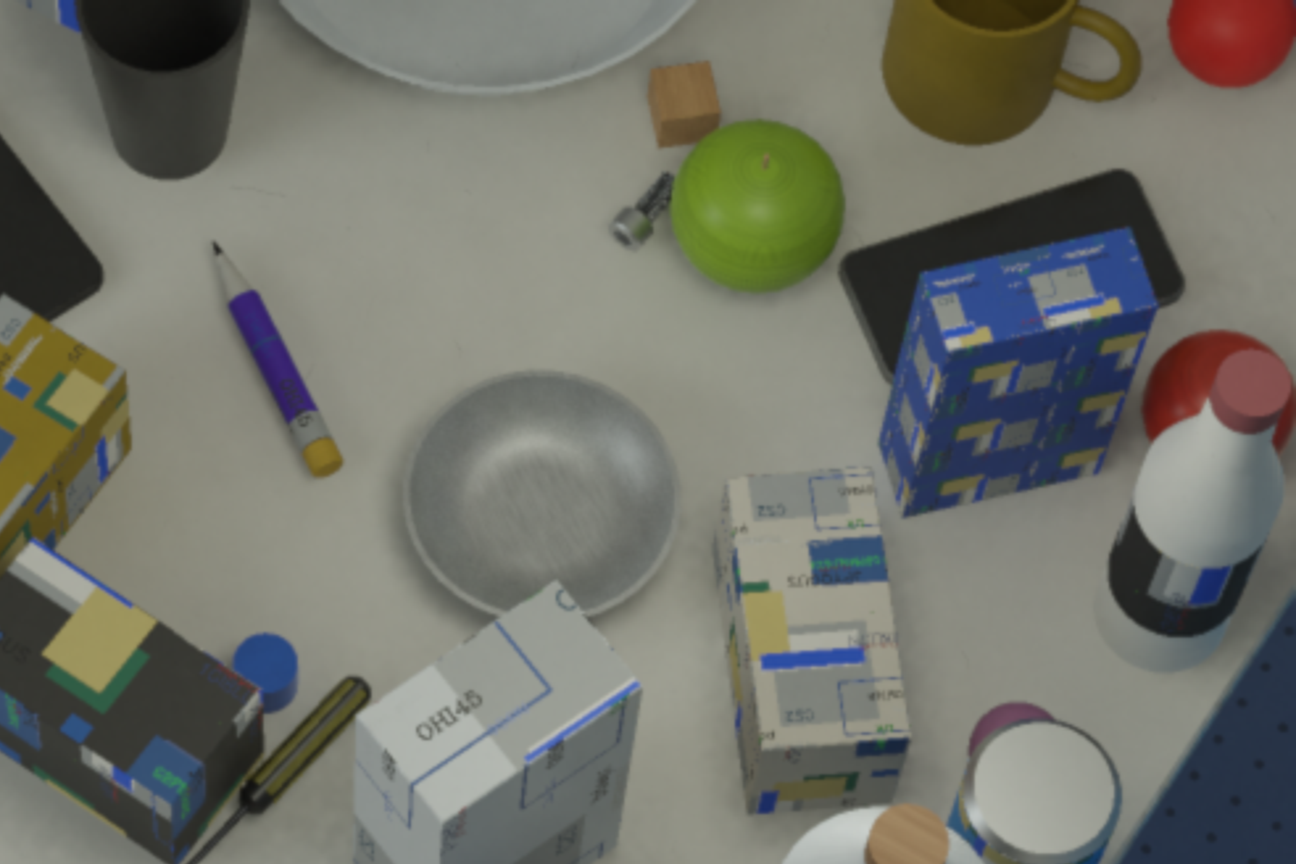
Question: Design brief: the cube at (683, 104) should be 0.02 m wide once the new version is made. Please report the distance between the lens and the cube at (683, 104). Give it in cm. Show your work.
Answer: Actual span ≈ 3.1 cm
Opposite edges: (652, 109), (717, 99)
Apparent span = √((717 − 652)² + (109 − 99)²) = 66 px
Focal length ≈ 4770 px
Distance from the camera = focal length × actual span ÷ apparent span = 4770 × 3.1 ÷ 66 = 224.0 cm
